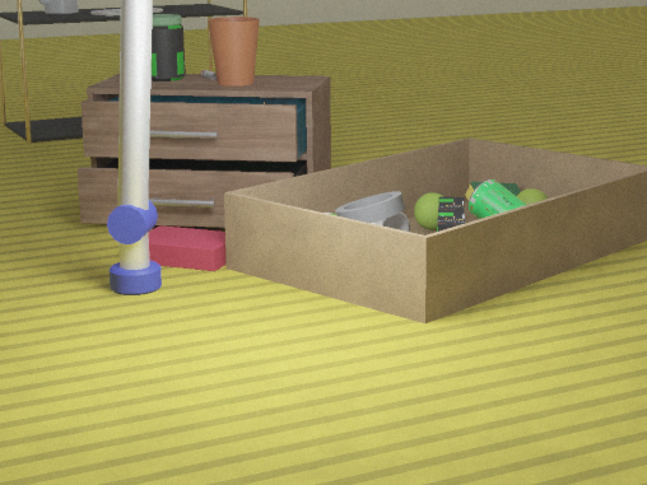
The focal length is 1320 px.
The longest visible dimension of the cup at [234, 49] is 0.12 m.
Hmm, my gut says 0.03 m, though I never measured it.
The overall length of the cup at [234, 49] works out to 0.12 m.
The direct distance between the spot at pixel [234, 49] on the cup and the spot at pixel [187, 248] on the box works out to 0.45 m.
